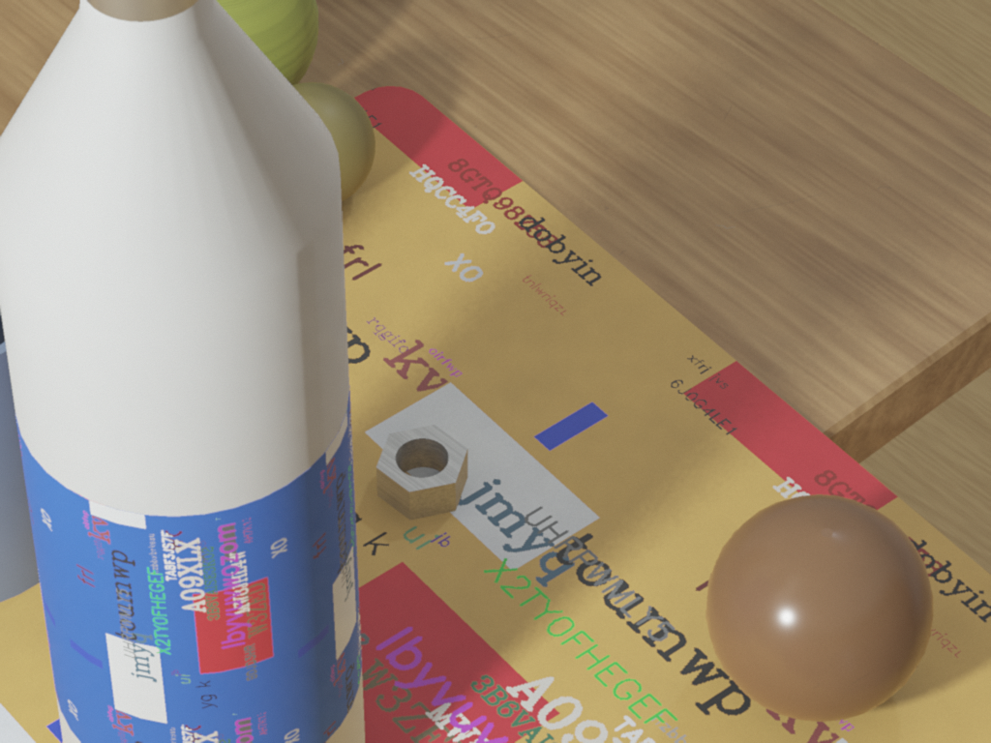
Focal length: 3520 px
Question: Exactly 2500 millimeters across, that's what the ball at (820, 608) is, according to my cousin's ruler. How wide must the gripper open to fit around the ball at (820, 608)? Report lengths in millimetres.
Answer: I think there's been a mix-up: it looks like 66 millimeters, not 2500 millimeters.

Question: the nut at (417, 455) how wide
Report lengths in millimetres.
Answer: ~28 millimeters.

